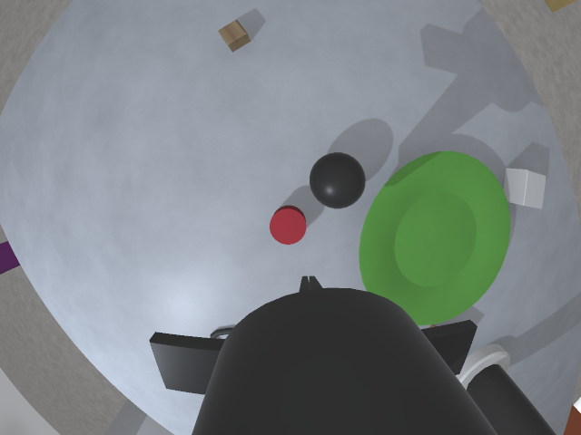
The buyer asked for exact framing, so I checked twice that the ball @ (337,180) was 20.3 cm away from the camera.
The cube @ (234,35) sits 20.6 cm from the camera.
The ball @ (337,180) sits 20.3 cm from the camera.
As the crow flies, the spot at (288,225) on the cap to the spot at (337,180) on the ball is 6.5 cm.
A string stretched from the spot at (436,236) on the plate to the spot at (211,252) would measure 24.3 cm.
